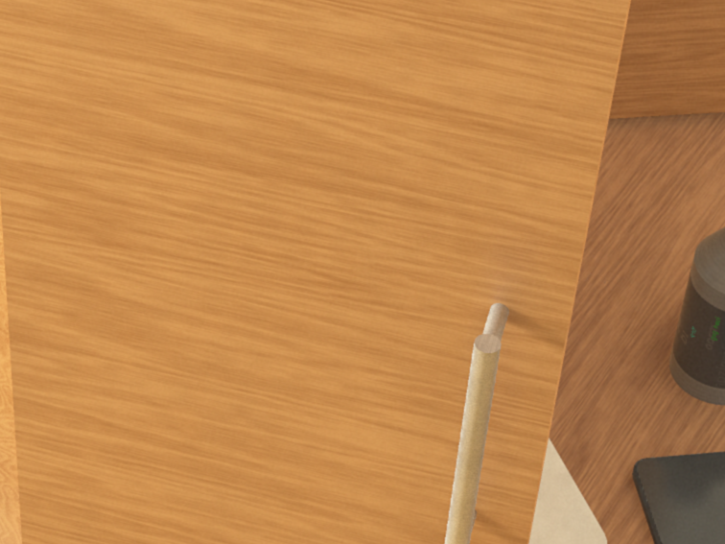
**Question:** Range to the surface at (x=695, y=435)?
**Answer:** 1.408 metres

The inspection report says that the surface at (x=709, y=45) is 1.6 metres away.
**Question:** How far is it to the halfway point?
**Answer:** 0.8 metres

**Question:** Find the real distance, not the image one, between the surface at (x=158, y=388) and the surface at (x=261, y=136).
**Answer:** 0.175 metres

